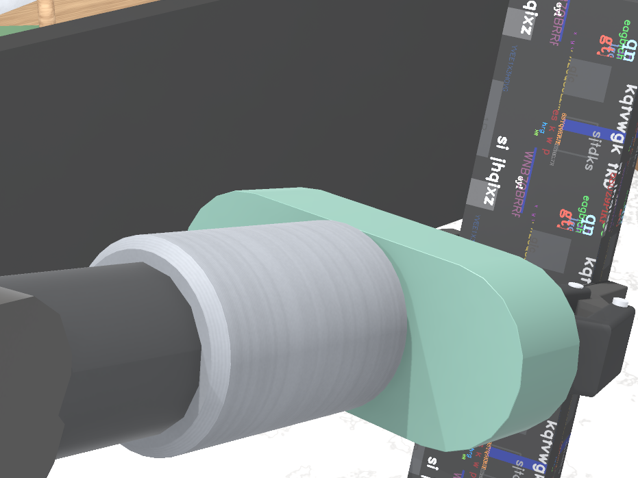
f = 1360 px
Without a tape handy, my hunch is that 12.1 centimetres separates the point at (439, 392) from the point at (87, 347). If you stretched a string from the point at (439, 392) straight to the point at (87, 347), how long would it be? About 11 centimetres
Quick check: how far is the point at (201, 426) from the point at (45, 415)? About 4.8 centimetres
